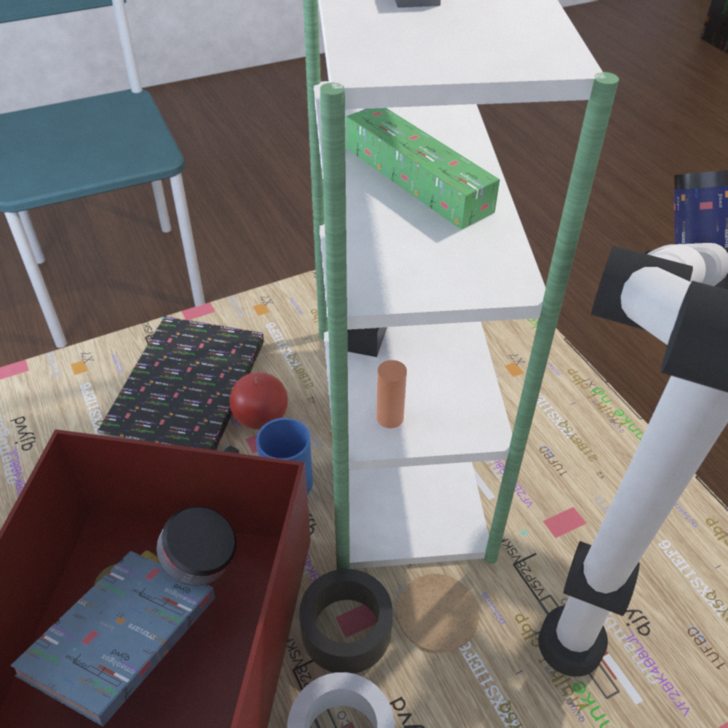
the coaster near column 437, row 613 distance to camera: 96 centimetres
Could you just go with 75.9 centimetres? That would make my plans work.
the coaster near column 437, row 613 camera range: 96 centimetres
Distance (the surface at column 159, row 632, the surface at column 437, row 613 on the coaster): 32.7 centimetres
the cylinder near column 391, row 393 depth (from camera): 83 centimetres
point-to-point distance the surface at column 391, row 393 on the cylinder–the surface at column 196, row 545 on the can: 28 centimetres
